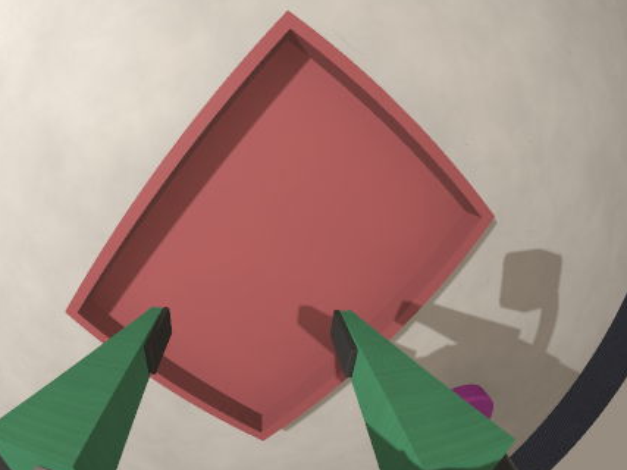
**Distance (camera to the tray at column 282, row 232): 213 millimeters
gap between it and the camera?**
213 millimeters

